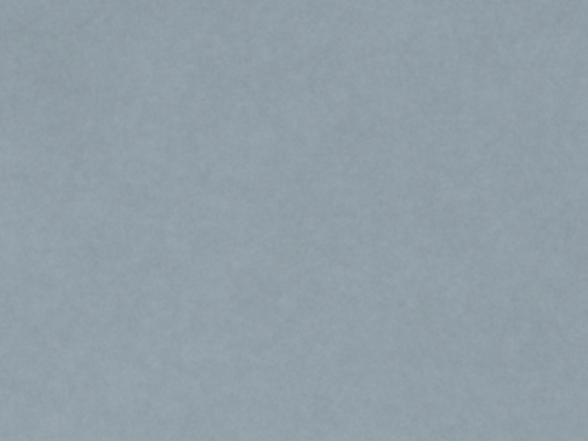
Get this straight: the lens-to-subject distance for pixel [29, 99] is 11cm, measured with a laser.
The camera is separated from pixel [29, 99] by 11cm.
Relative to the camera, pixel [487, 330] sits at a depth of 10.6cm.
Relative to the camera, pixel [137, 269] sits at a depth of 10.5cm.
